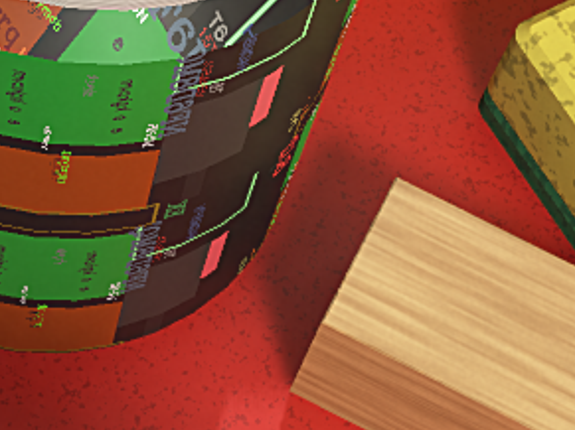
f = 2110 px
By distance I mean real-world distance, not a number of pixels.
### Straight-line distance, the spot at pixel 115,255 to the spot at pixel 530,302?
2.7 inches

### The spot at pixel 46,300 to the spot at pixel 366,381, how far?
2.1 inches

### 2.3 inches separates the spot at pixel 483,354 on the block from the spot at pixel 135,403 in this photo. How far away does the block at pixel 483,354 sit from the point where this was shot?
12.8 inches

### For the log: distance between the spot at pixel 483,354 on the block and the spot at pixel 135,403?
2.3 inches

